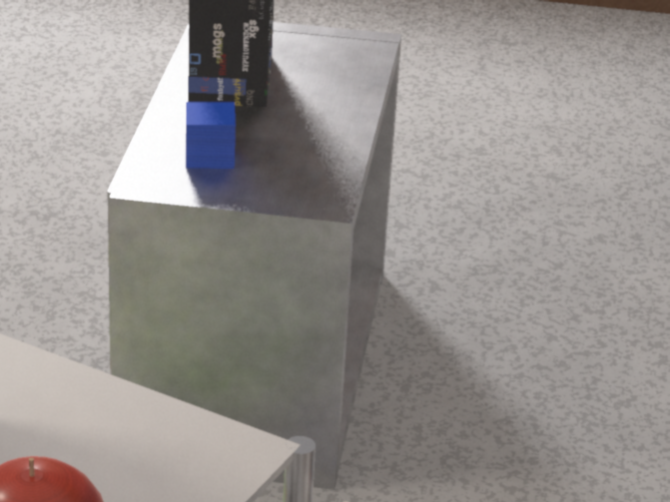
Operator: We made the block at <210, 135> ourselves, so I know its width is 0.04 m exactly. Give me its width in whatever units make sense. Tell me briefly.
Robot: From what you told me, 0.04 m.
